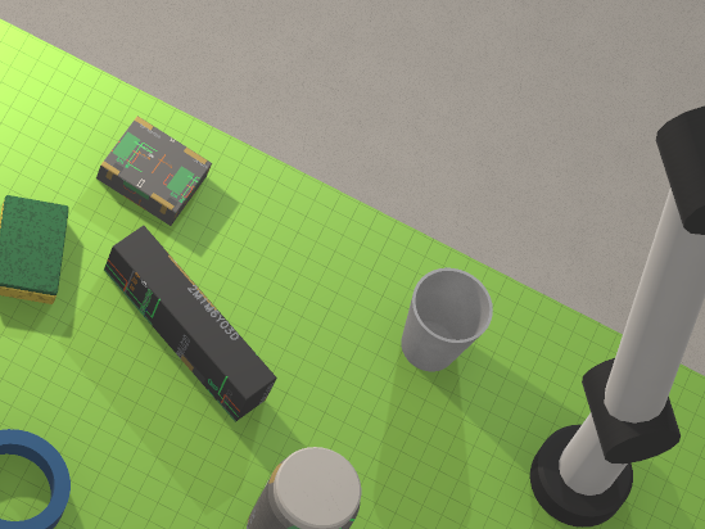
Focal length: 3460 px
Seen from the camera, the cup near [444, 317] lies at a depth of 3.33 meters.
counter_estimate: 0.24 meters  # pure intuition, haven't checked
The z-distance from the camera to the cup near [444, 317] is 3.33 meters.
